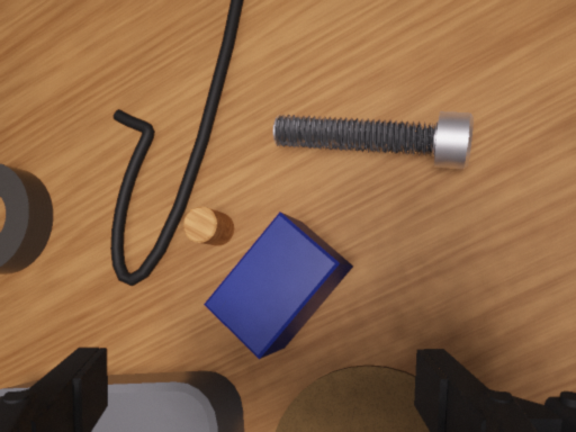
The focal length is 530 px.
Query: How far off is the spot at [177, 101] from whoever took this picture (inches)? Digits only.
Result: 11.4
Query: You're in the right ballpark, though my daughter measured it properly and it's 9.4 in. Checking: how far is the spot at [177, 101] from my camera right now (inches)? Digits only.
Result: 9.4
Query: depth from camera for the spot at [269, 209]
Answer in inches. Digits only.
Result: 8.7
